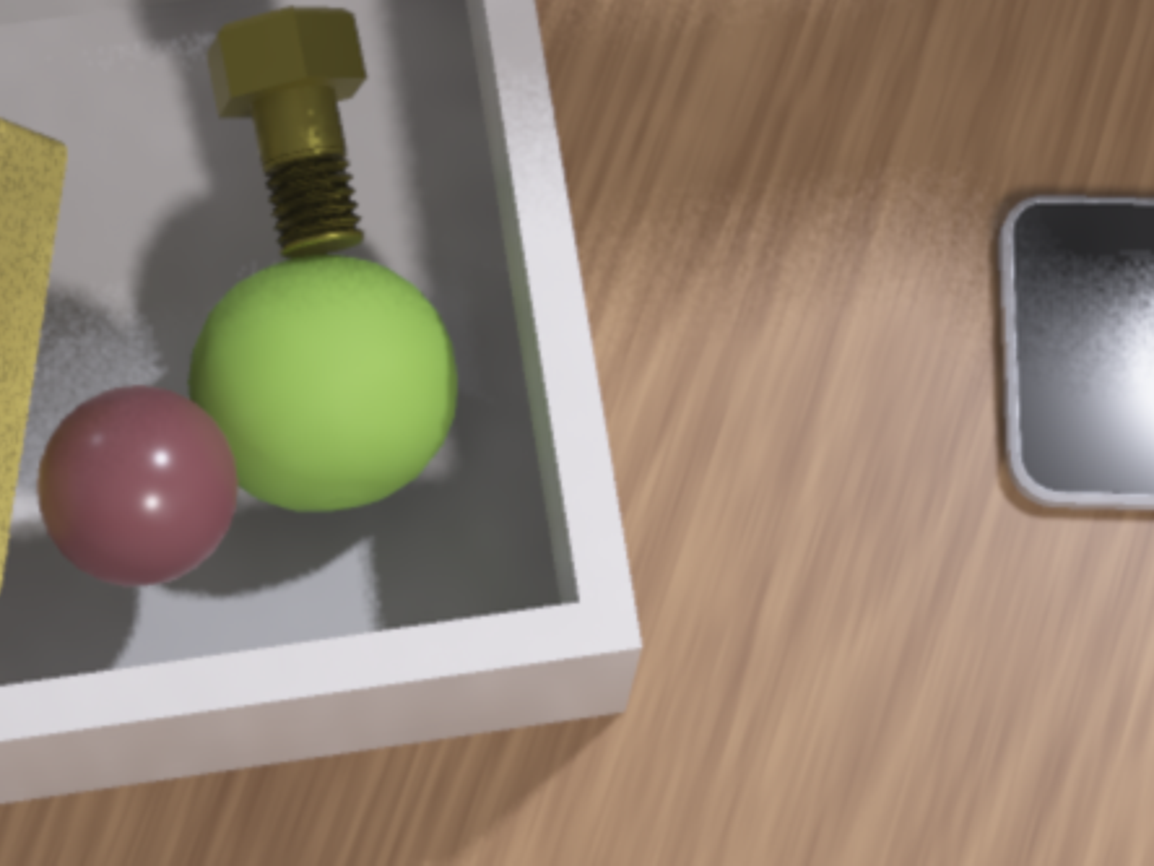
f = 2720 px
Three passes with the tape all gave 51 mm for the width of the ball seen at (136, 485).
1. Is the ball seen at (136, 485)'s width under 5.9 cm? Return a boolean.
True
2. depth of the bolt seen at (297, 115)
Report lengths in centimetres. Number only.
73.1
